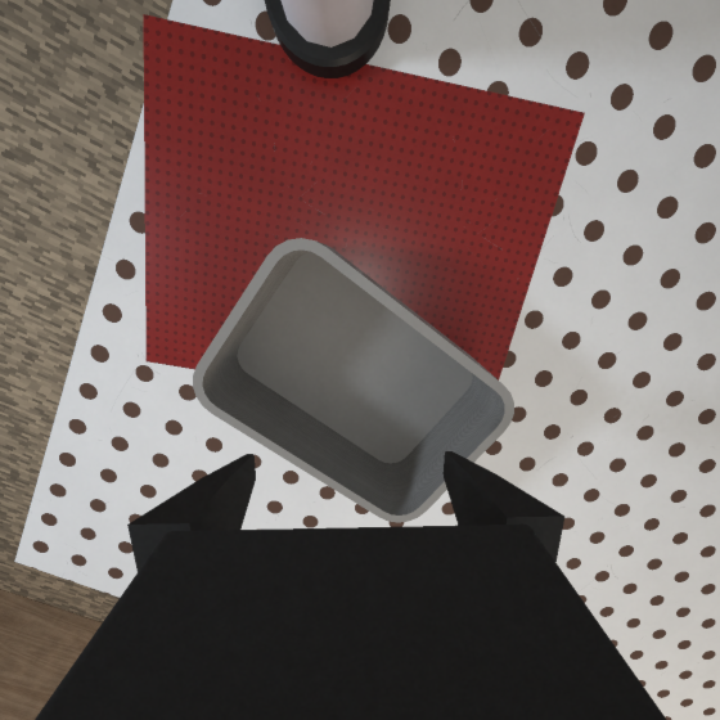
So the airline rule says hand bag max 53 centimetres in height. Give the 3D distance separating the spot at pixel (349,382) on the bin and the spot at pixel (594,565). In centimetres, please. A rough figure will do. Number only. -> 39
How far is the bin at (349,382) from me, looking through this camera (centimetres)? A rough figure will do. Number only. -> 34
